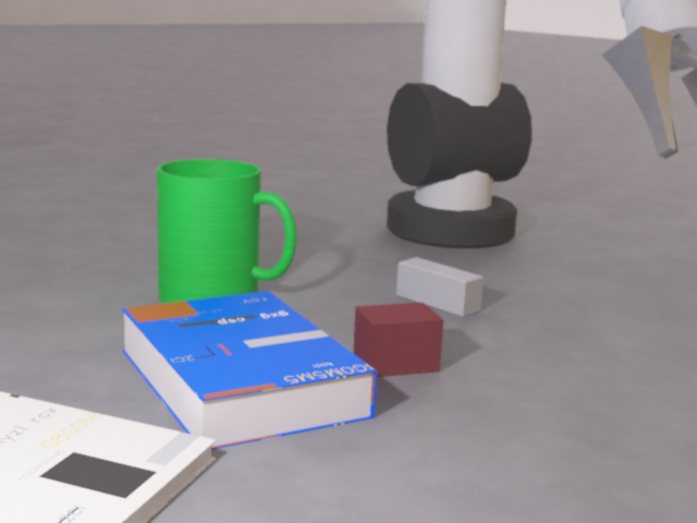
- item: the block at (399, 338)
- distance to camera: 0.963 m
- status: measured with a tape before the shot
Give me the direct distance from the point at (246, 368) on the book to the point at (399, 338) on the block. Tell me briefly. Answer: 0.177 m
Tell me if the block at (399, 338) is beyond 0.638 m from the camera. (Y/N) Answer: Y
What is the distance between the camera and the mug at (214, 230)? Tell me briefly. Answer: 1.104 m from the camera.
